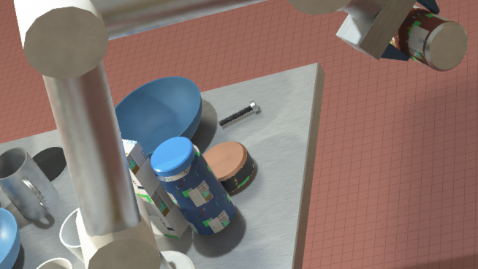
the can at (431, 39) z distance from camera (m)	1.81
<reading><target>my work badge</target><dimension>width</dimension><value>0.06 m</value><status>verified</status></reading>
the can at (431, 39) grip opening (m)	0.06
